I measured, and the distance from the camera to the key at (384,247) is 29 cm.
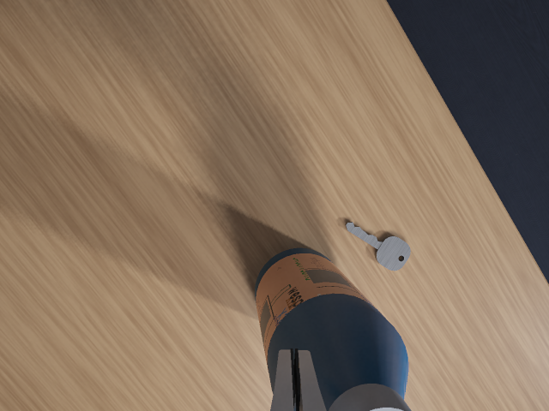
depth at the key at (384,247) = 29 cm
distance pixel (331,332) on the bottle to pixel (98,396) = 21 cm
